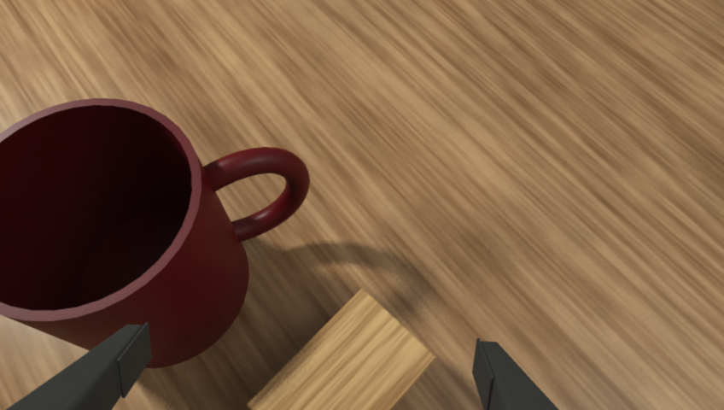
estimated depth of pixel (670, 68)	299 millimetres
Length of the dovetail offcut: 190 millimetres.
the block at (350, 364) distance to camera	178 millimetres
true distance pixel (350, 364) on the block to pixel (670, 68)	260 millimetres
